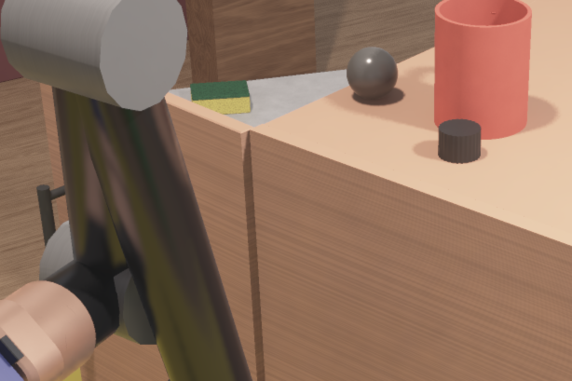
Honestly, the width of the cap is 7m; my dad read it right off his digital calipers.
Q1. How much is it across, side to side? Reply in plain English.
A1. I think there's been a mix-up: it looks like 0.03m, not 7m.

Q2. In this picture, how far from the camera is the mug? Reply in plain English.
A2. About 1.068m from the camera.

